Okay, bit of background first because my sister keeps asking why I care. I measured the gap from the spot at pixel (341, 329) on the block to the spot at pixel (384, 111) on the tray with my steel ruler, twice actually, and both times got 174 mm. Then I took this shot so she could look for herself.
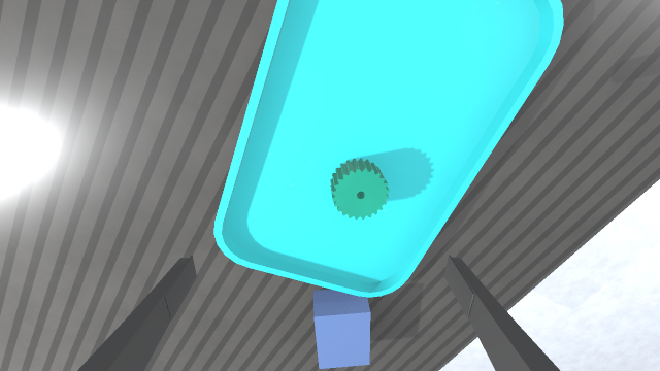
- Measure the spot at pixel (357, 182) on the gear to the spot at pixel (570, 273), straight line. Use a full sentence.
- Going straight from the spot at pixel (357, 182) on the gear to the spot at pixel (570, 273) covers 1247 mm.
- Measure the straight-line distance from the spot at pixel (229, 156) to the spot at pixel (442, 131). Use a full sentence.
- The spot at pixel (229, 156) and the spot at pixel (442, 131) are 146 mm apart.
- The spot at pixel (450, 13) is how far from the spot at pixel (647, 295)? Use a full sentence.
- As the crow flies, the spot at pixel (647, 295) to the spot at pixel (450, 13) is 1576 mm.
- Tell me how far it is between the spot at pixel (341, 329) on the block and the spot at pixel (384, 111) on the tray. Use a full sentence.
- From the spot at pixel (341, 329) on the block to the spot at pixel (384, 111) on the tray it is 174 mm.
